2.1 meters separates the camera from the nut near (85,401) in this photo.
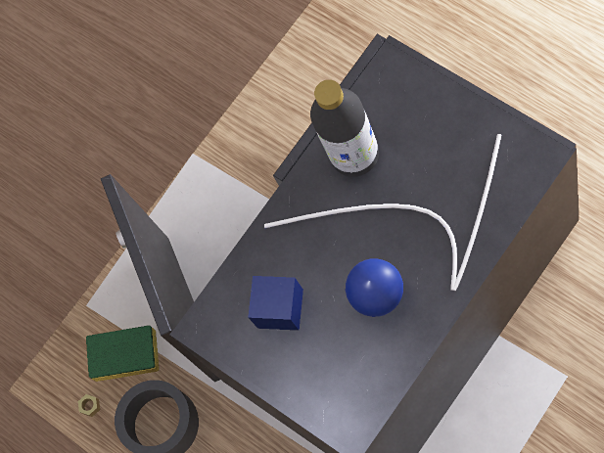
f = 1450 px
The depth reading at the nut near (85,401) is 2.1 meters.
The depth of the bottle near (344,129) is 1.7 meters.
